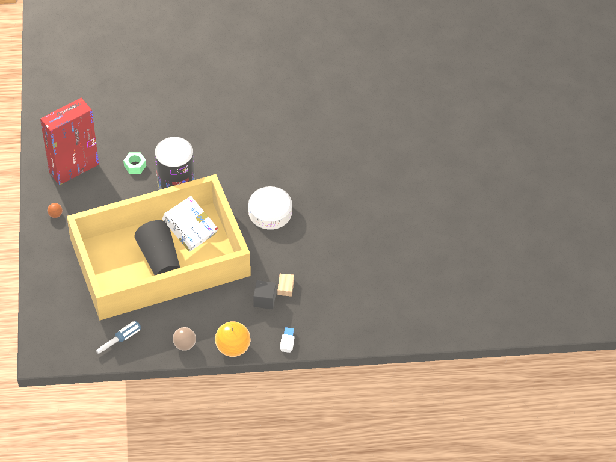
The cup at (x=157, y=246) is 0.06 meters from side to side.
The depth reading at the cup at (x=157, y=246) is 3.2 meters.
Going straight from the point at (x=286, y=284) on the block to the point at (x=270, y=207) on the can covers 0.17 meters.
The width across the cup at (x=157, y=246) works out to 0.06 meters.
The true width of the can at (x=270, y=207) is 0.08 meters.
